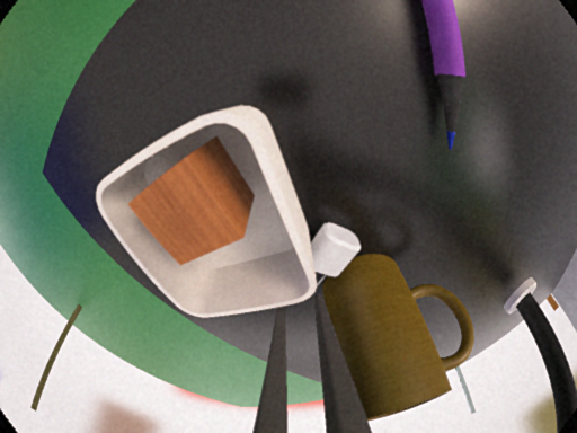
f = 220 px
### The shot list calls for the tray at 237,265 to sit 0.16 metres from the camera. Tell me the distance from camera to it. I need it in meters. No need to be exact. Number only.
0.14

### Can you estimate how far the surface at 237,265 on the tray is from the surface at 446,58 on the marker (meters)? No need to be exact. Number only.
0.18

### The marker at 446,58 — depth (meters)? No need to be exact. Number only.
0.07

